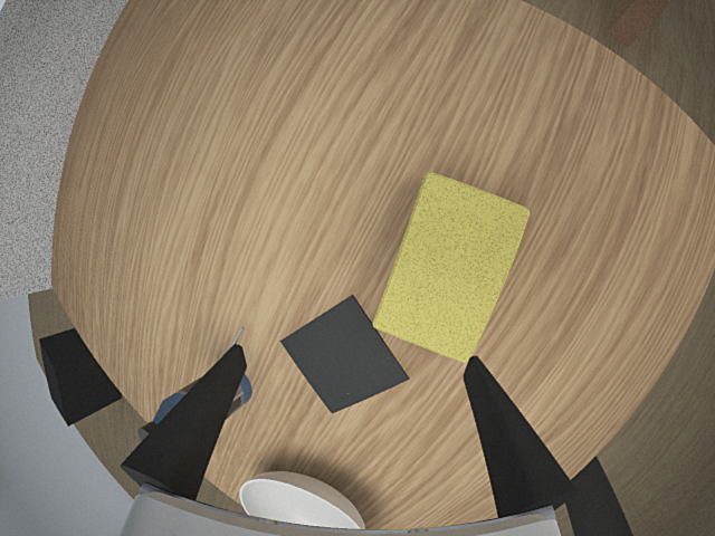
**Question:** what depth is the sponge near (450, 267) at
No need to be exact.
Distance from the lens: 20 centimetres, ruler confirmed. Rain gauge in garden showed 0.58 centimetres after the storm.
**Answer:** 20 centimetres

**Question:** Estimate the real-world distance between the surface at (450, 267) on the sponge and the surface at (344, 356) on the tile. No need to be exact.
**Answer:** Around 13 centimetres

